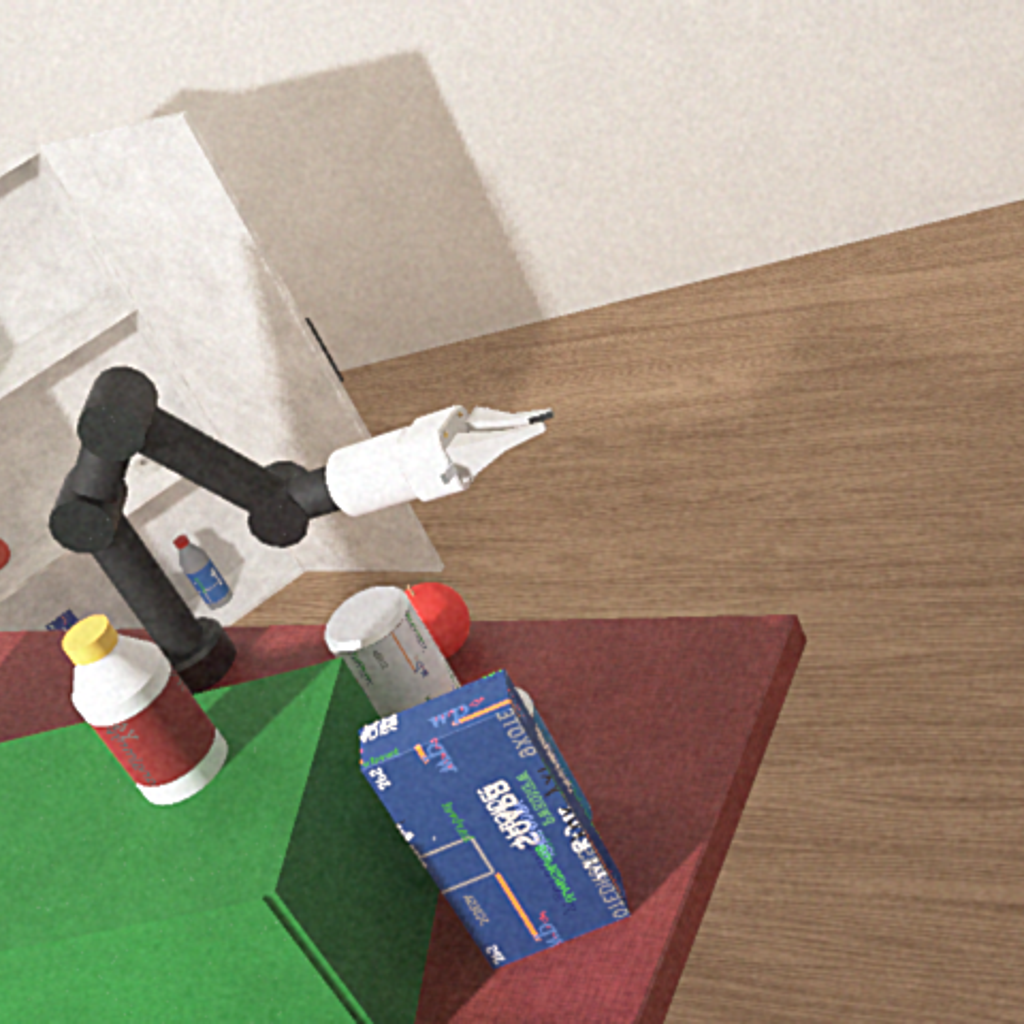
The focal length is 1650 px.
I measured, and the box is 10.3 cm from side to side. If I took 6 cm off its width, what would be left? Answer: 4.3 cm.
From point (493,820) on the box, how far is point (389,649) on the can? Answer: Approx. 23.5 cm.
